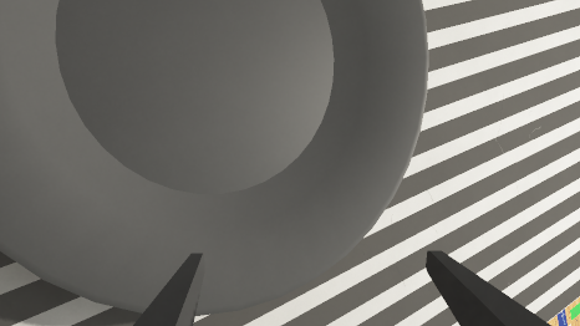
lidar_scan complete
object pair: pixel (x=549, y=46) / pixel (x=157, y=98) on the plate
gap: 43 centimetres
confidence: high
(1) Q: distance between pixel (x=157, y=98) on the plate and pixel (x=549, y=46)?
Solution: 43 centimetres
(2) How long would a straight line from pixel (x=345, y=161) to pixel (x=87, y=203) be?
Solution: 18.3 centimetres
